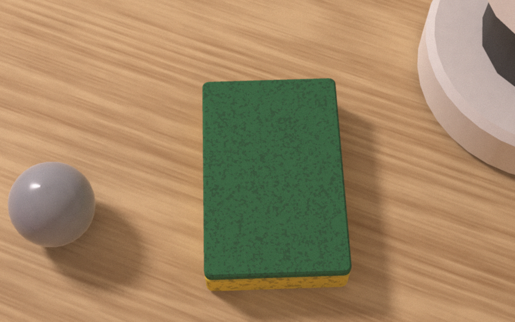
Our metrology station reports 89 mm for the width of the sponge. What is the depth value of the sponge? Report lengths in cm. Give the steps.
Real span = 8.9 cm (your figure)
Edge pixels: (203, 186), (344, 181)
Span in the image = √((344 − 203)² + (186 − 181)²) = 141 px
Focal length ≈ 870 px
Depth = focal length × real span ÷ span in the image = 870 × 8.9 ÷ 141 = 54.9 cm
